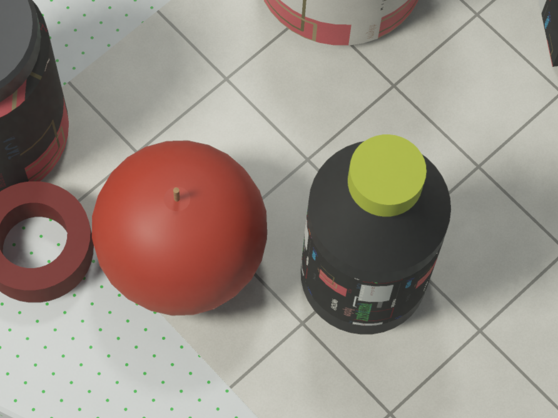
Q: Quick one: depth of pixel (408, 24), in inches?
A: 31.6 inches
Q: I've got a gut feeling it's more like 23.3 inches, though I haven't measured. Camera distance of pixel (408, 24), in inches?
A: 31.6 inches
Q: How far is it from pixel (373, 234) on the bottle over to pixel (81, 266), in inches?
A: 6.1 inches
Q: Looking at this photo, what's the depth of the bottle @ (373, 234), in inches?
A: 25.6 inches
